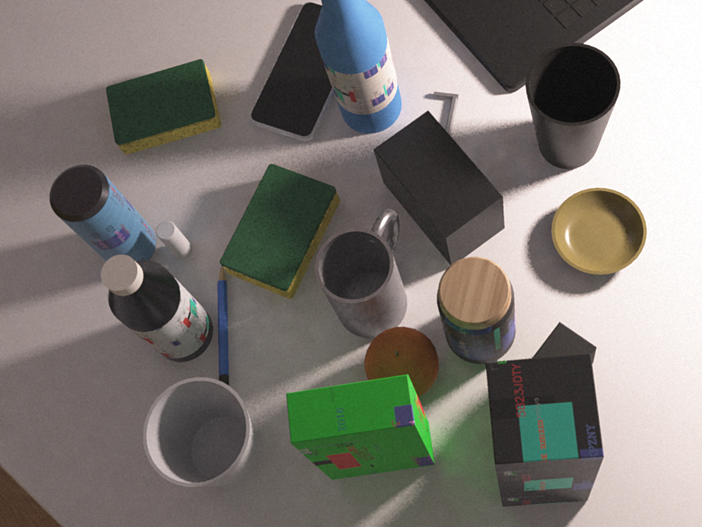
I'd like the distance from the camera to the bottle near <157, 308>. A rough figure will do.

Roughly 0.88 meters.

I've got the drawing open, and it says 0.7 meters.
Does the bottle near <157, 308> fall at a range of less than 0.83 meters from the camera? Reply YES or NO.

YES

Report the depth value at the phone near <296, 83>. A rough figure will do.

The camera is 0.85 meters from the phone near <296, 83>.

